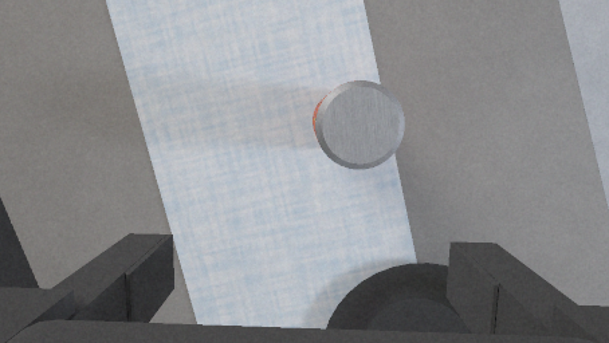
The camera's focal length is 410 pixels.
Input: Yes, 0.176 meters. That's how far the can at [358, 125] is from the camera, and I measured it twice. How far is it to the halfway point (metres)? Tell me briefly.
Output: It works out to 0.088 meters.
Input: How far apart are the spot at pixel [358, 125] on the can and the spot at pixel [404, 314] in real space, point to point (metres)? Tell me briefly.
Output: Straight line: 0.17 meters.
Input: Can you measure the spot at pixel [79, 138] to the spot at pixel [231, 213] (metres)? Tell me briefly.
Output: 0.115 meters
